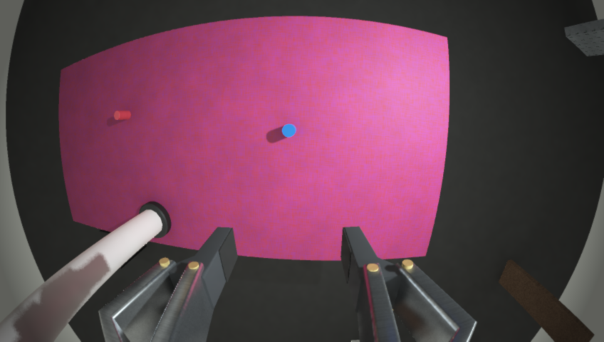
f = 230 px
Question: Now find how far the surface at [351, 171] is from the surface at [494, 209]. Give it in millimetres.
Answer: 1656

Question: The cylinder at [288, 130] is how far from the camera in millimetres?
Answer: 390

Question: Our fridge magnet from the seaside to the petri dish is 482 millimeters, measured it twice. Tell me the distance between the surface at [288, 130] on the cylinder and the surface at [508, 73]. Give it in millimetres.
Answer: 1798

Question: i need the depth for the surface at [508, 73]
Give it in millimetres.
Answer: 1091

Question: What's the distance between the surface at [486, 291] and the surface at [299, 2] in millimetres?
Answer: 2815

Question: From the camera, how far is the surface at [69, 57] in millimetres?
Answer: 1116

